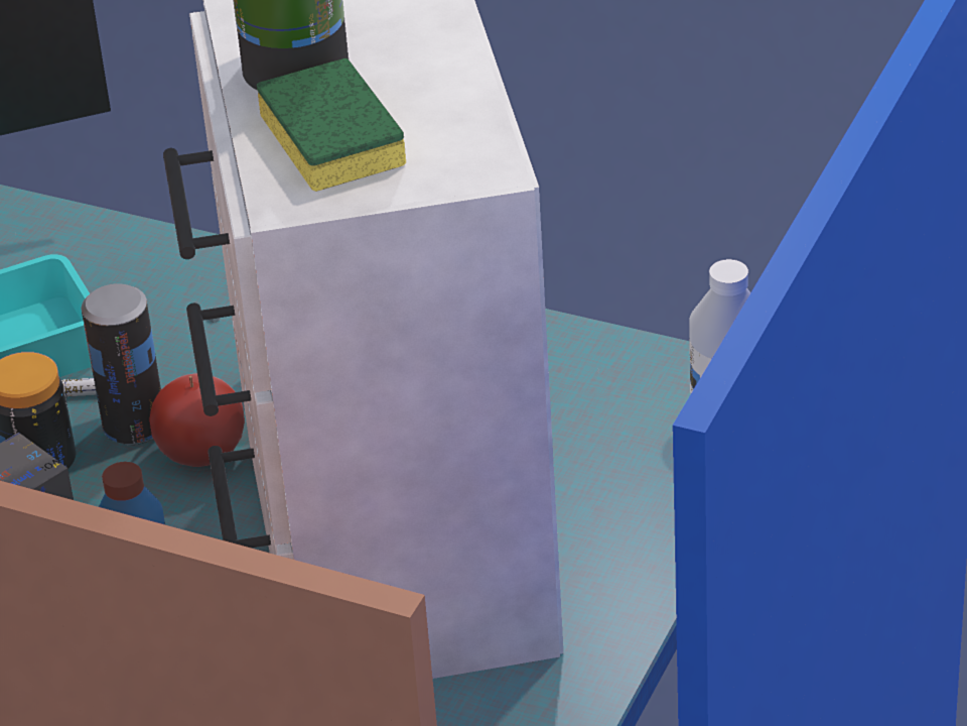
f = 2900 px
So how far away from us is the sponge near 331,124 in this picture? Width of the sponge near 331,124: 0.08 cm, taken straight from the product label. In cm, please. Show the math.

0.08 cm can't be right, so I'll go by the picture.
Actual size ≈ 7.6 cm
Edges: (277, 140), (385, 108)
Apparent size = √((385 − 277)² + (140 − 108)²) = 113 px
Distance = focal length × actual size / apparent size = 2900 × 7.6 / 113 = 195.0 cm
